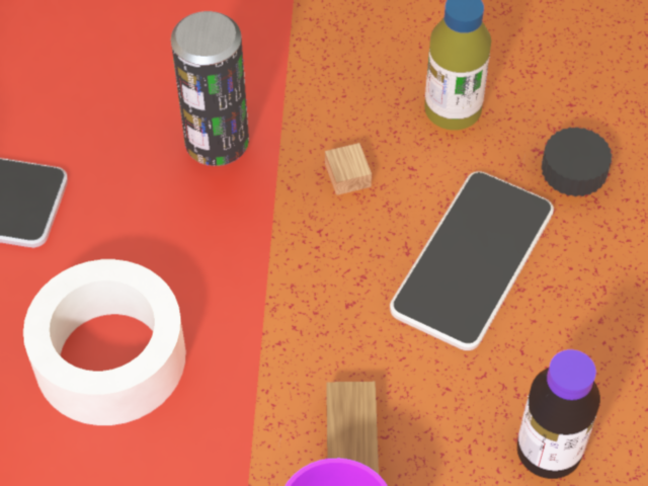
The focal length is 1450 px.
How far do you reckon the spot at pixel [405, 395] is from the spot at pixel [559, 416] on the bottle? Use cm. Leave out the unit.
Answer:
14.5
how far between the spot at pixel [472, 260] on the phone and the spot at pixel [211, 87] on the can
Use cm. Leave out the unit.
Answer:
24.1
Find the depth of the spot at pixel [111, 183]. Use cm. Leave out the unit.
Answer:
117
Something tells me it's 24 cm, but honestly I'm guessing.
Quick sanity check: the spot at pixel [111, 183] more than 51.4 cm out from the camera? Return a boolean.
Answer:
True
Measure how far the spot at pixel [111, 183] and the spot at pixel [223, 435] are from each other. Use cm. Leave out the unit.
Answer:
24.6
